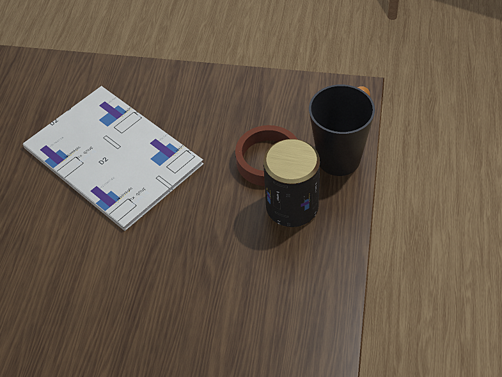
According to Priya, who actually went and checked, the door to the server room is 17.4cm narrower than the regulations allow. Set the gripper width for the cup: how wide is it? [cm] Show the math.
Distance from the camera ~ 111.7 cm
Edge pixels: (312, 130), (369, 130)
Apparent span = 369 - 312 = 57 px
Focal length ~ 820 px
Physical span = distance from the camera * apparent span / focal length = 111.7 * 57 / 820 = 7.8 cm
